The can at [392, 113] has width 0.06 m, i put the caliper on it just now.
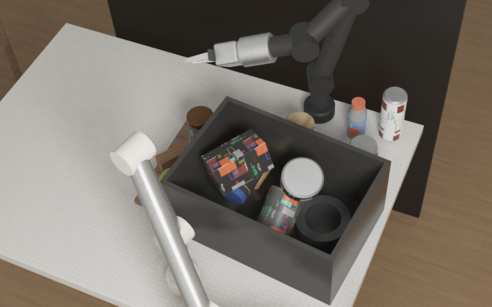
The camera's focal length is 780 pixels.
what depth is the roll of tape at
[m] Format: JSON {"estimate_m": 1.95}
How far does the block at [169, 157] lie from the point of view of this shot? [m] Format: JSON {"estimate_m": 2.08}
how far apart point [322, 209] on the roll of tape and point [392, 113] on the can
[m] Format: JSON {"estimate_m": 0.31}
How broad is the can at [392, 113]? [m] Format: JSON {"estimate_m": 0.06}
